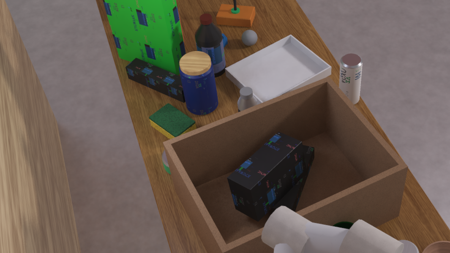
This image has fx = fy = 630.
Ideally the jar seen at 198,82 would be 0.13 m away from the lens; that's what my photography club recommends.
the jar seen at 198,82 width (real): 0.08 m.
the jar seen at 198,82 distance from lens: 1.49 m.
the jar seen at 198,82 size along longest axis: 0.16 m.
